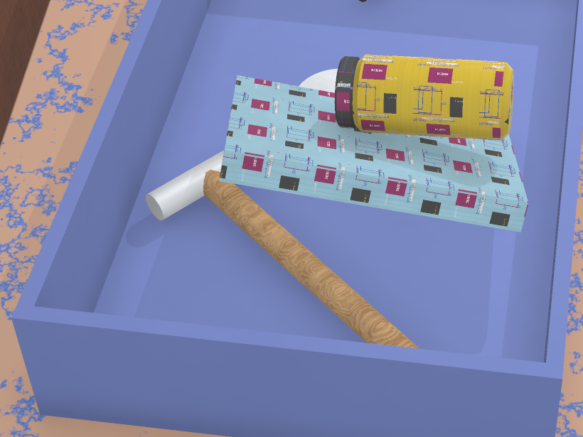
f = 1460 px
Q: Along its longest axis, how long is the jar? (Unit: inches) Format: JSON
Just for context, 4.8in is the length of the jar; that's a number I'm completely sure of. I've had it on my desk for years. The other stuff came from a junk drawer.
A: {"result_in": 4.8}
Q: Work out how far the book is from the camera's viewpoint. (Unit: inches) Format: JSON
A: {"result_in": 38.5}
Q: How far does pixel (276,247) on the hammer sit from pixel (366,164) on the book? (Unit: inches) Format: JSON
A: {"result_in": 3.7}
